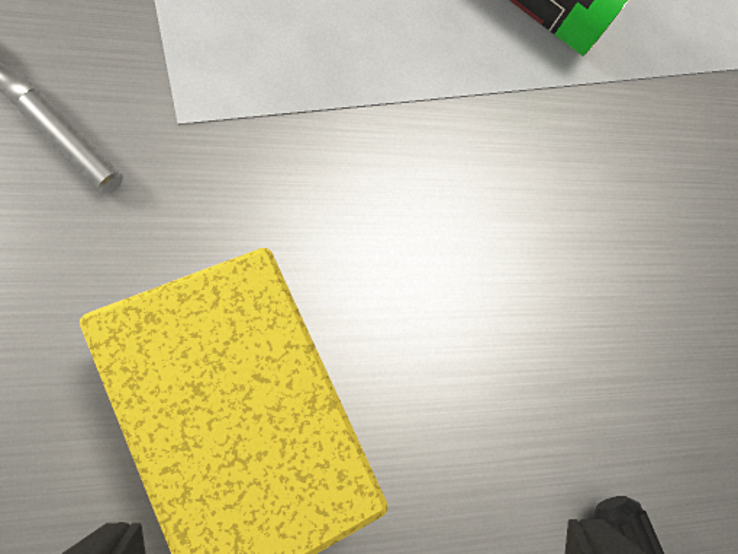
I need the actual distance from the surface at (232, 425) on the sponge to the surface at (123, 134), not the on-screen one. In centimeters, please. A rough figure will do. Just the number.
12
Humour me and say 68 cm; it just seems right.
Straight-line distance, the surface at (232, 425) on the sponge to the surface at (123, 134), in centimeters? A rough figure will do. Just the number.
12
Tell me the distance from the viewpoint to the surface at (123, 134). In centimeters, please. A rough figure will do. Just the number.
21
